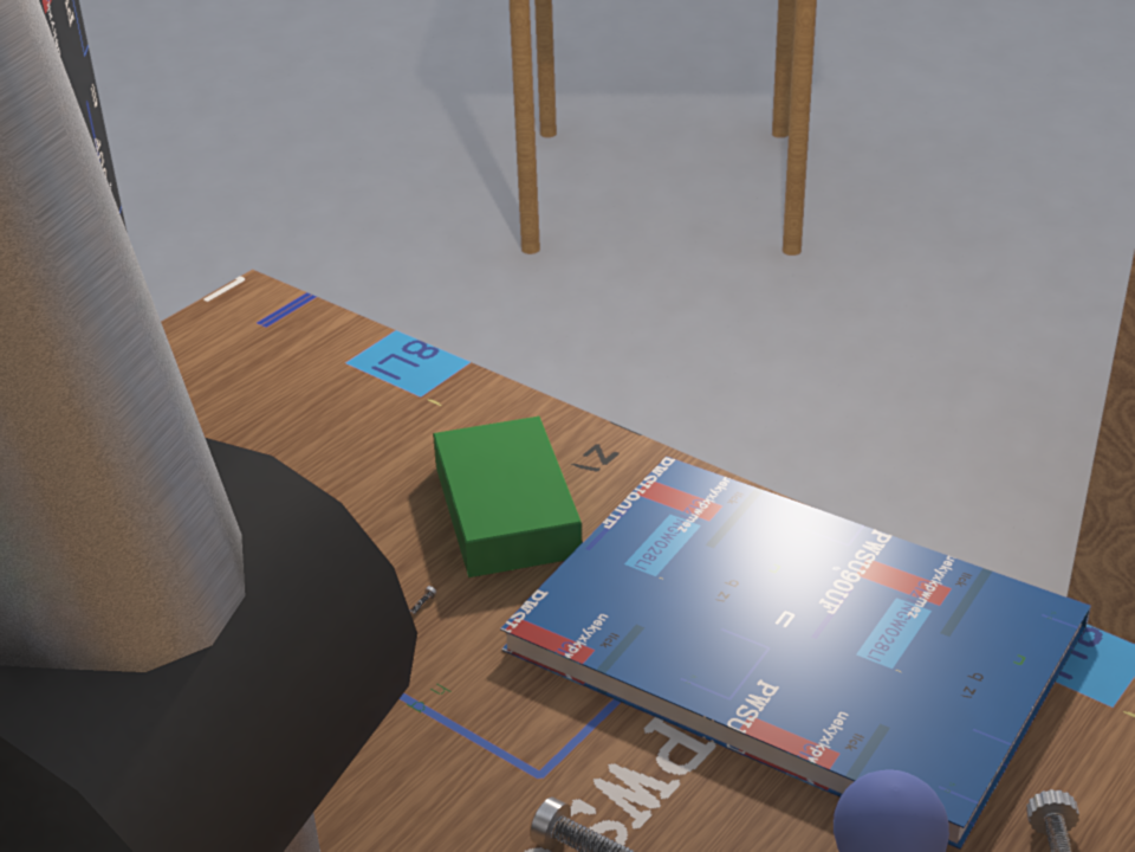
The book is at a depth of 72.7 cm.
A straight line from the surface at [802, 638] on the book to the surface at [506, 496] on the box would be 16 cm long.
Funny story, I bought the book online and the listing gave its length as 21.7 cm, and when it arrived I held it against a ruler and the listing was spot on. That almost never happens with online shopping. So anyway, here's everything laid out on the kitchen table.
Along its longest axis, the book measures 21.7 cm.
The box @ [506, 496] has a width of 5.8 cm.
